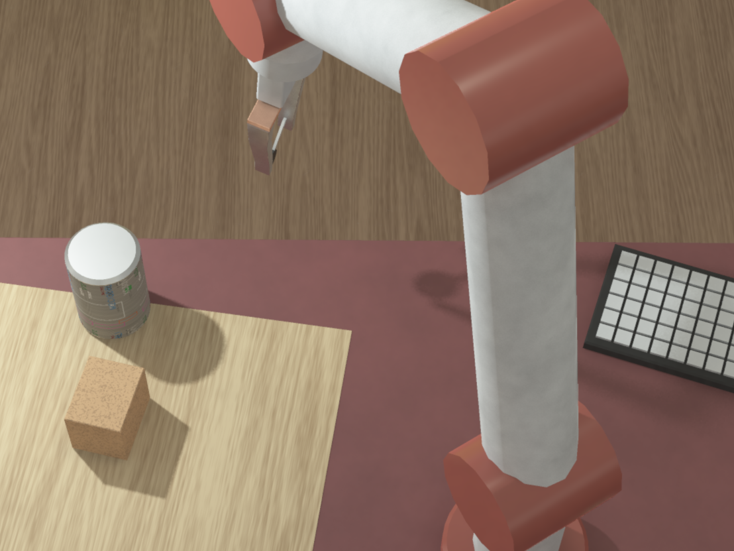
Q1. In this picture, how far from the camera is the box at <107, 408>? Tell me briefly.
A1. 1.52 metres, roughly.

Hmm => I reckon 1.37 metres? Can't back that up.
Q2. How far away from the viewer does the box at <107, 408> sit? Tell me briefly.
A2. Somewhere near 1.52 metres.

